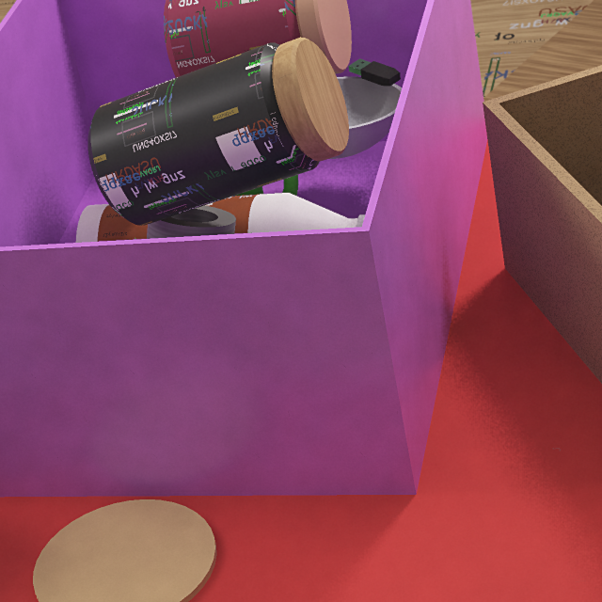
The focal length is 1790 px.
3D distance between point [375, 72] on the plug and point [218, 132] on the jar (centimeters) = 24.8
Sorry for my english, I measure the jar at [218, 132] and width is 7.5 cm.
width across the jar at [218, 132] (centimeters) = 7.5
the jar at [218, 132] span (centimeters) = 15.1
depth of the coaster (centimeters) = 97.7
